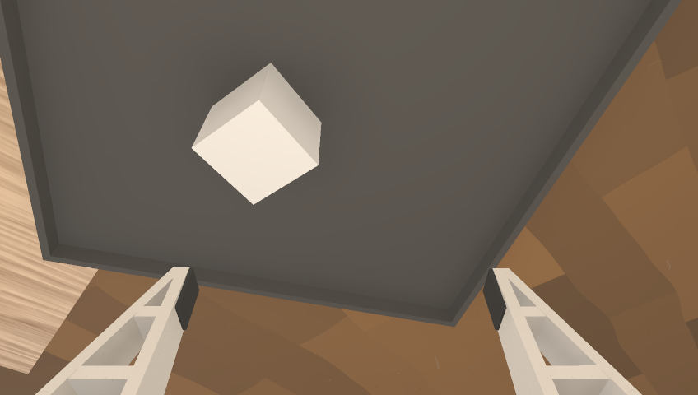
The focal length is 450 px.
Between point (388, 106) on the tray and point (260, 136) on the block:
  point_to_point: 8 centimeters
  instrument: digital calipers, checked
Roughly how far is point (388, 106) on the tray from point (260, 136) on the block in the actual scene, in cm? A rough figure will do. 8
